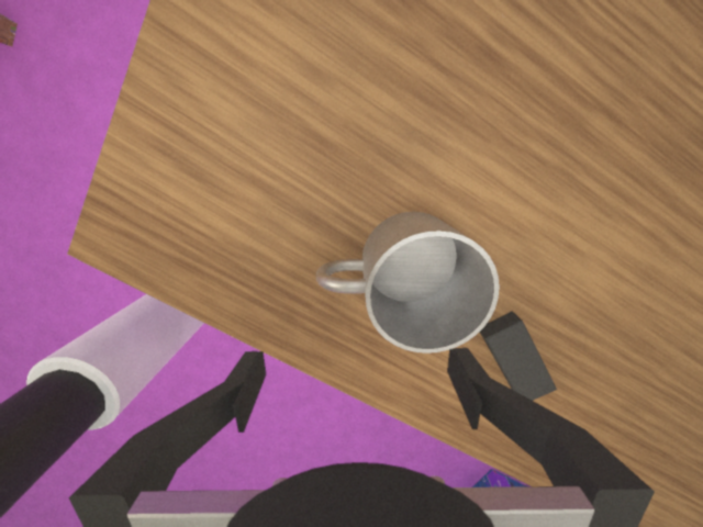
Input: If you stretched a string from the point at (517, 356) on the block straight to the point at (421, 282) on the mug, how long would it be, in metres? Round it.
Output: 0.11 metres
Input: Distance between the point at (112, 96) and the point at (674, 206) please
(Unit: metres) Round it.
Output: 1.45 metres
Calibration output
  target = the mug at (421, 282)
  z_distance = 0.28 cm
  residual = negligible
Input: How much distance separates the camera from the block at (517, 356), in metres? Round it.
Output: 0.28 metres
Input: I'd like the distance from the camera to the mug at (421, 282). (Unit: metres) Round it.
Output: That 0.28 cm doesn't fit this picture. I'd estimate 0.28 metres.
